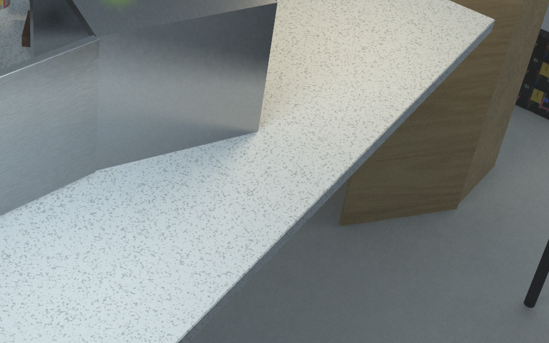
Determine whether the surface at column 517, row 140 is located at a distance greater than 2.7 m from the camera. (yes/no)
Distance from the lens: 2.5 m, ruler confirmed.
no
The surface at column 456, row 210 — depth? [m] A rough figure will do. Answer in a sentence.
The camera is 2.3 m from the surface at column 456, row 210.
